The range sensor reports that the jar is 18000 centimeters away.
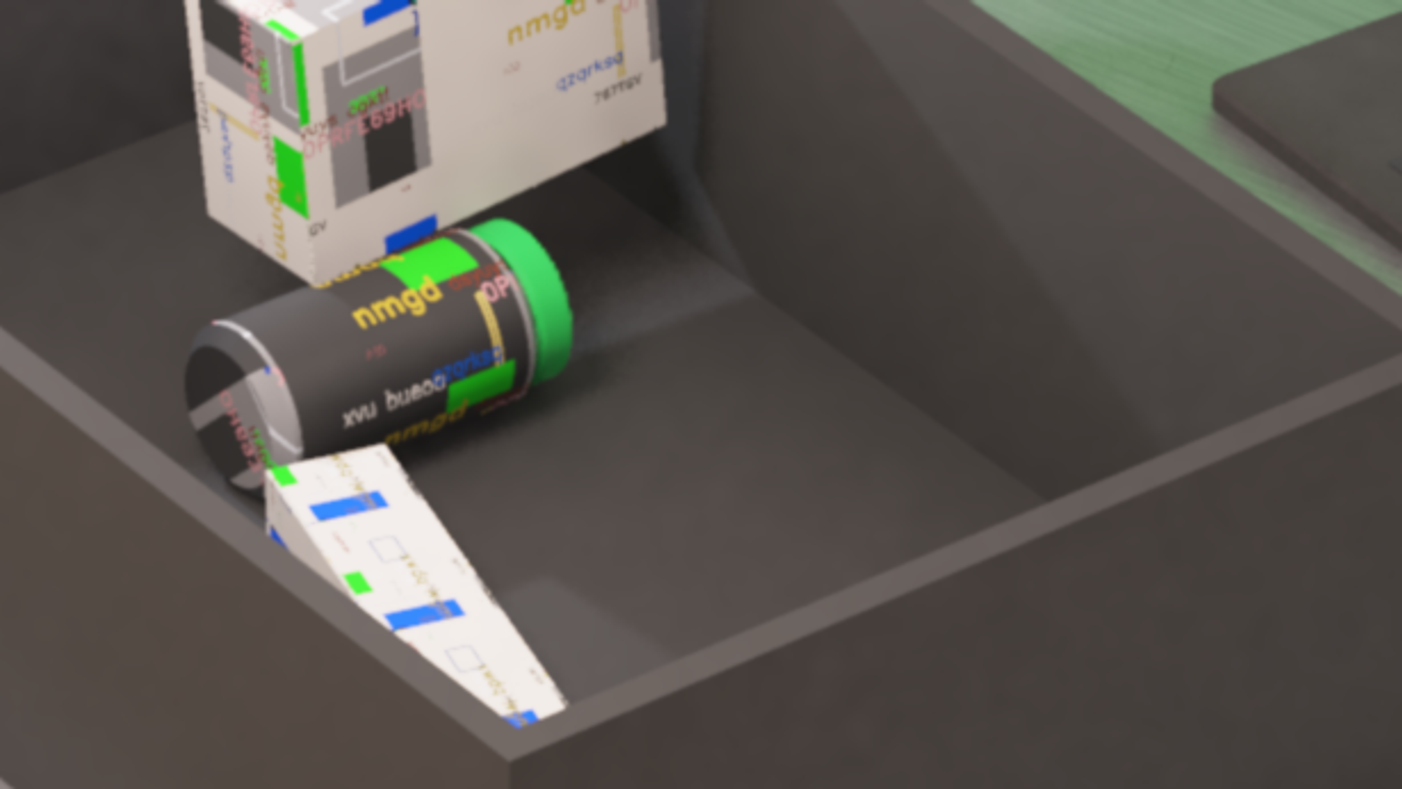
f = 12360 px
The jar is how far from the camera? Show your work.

18000 centimeters can't be right, so I'll go by the picture.
Physical span ≈ 6.2 cm
Opposite edges: (346, 275), (412, 440)
Apparent span = √((412 − 346)² + (440 − 275)²) = 178 px
Distance = focal length × physical span ÷ apparent span = 12360 × 6.2 ÷ 178 = 430.5 cm
